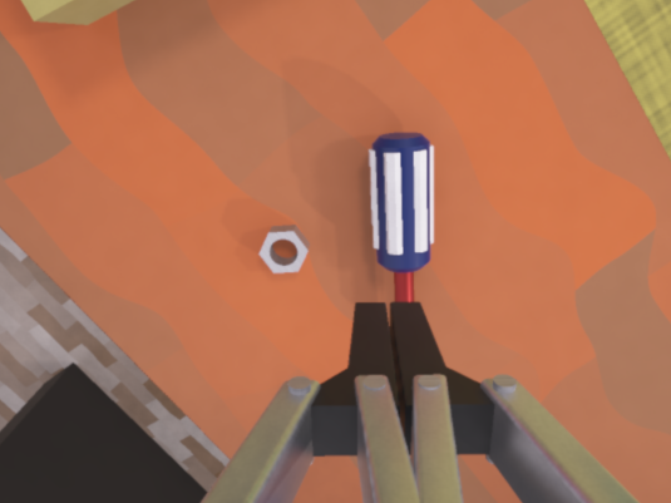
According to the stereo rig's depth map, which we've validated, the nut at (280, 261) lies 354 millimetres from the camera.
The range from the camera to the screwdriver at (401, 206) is 313 millimetres.
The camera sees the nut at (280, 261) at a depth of 354 millimetres.
